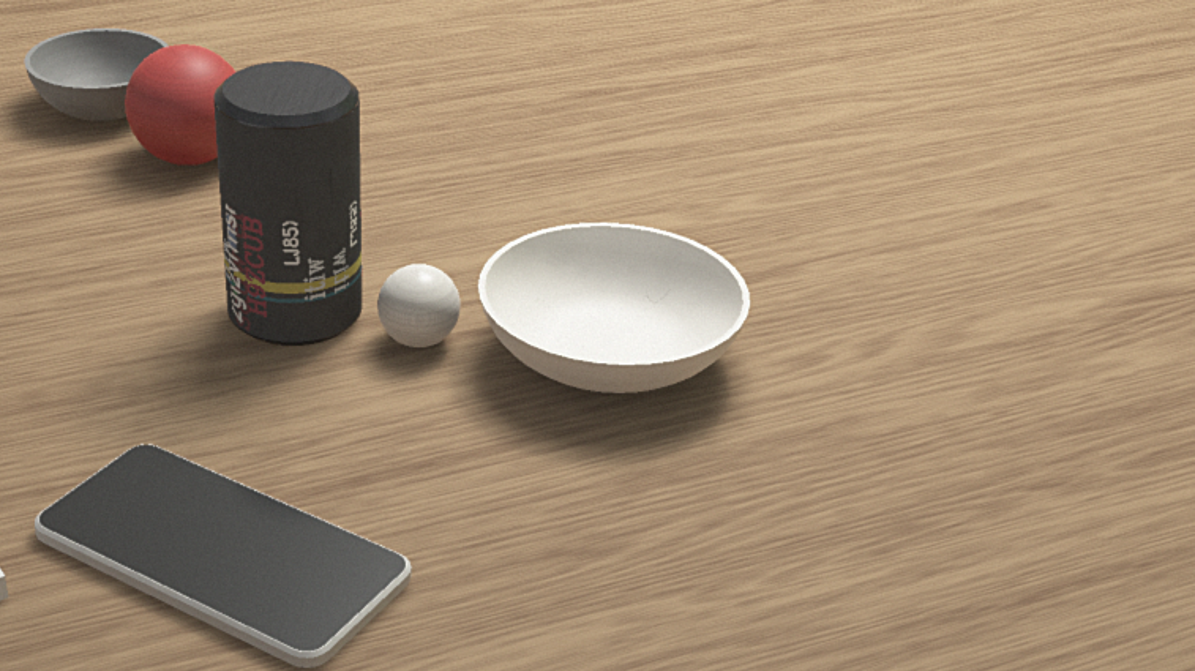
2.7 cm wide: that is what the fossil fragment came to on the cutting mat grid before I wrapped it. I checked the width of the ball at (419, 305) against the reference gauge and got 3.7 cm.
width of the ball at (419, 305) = 3.7 cm
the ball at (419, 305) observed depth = 79.1 cm
